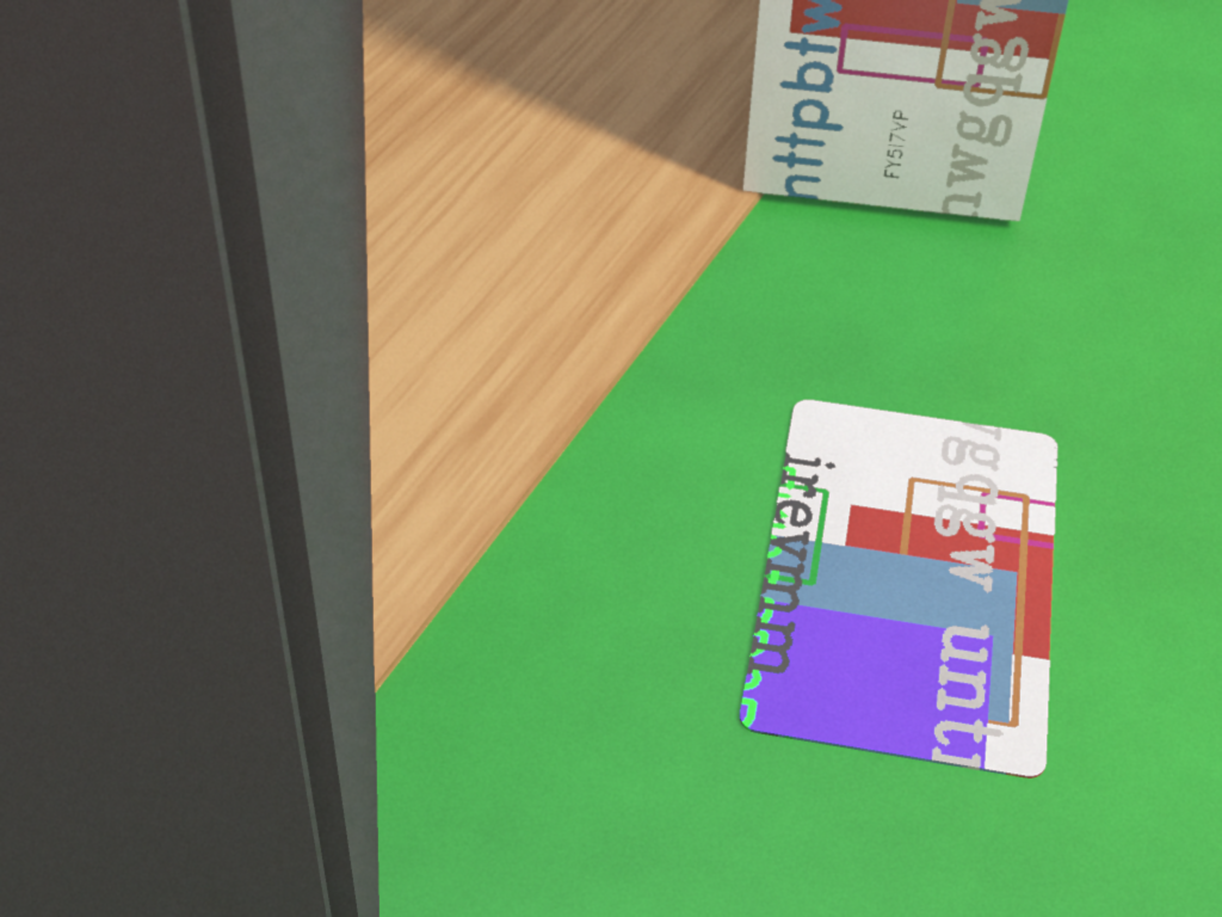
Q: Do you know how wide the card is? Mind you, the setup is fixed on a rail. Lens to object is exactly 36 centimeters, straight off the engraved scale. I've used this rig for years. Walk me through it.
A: Distance = 36.0 cm, as given
Endpoints: (767, 561), (1050, 608)
Span in the image = √((1050 - 767)² + (608 - 561)²) = 287 px
Focal length ≈ 1900 px
Actual span = distance × span in the image / focal length = 36.0 × 287 / 1900 = 5.4 cm
